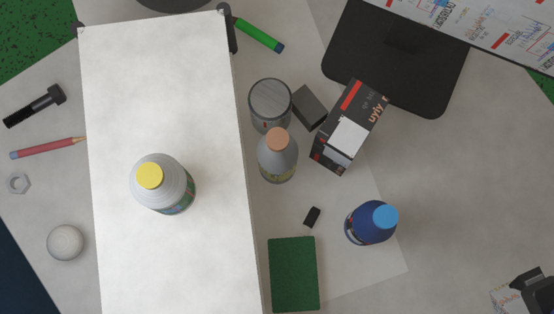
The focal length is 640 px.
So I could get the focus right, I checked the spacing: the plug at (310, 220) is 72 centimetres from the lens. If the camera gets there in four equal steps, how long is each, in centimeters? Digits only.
18
